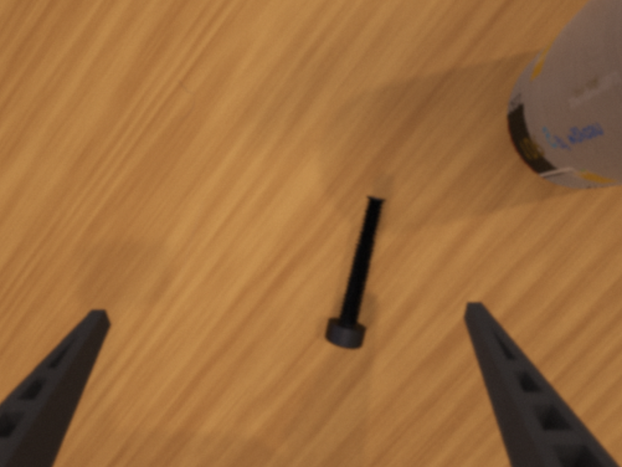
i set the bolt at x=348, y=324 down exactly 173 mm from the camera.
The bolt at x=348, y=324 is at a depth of 173 mm.
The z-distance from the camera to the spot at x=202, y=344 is 195 mm.
